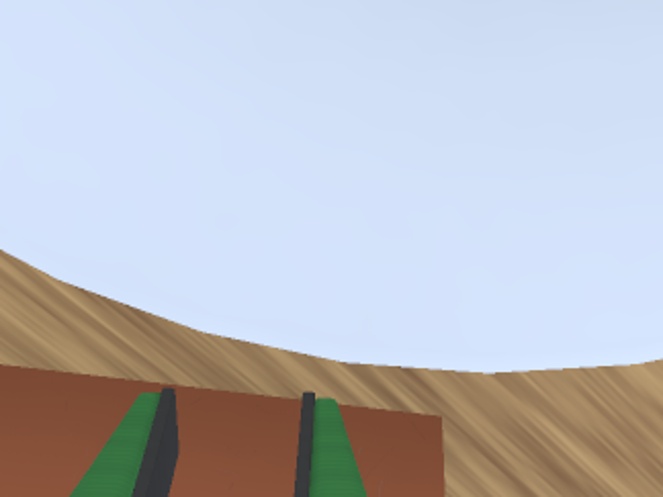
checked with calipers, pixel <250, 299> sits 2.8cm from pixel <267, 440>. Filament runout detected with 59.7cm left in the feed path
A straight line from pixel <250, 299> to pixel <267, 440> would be 2.8cm long.
